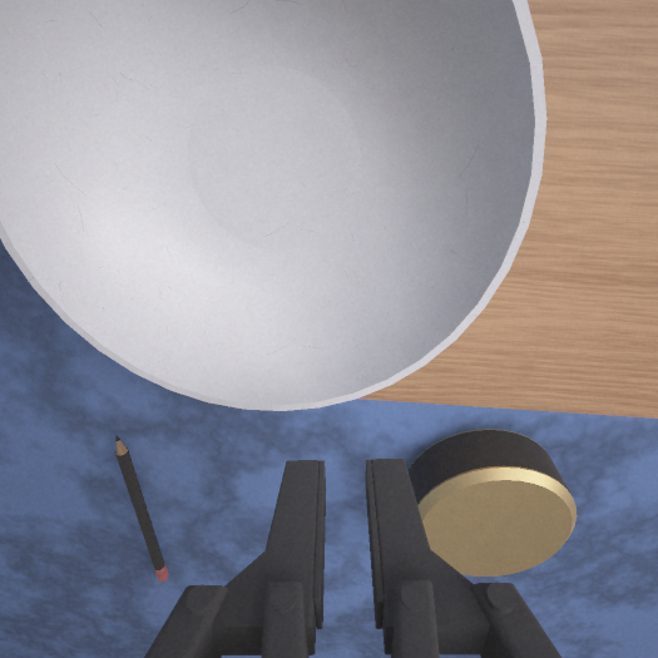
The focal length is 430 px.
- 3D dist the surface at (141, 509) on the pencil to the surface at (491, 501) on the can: 20.6 centimeters
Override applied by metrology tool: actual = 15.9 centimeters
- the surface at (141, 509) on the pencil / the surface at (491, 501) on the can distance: 15.9 centimeters
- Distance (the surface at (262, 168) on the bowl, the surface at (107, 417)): 12.8 centimeters
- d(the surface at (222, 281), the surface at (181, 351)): 2.7 centimeters
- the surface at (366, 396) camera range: 17.3 centimeters
